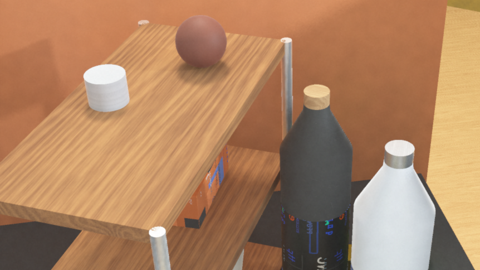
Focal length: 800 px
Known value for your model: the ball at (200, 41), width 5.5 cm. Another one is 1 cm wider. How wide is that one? 6.5 cm
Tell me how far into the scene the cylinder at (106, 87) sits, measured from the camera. roughly 80.3 cm
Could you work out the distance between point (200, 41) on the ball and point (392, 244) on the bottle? roughly 29.7 cm
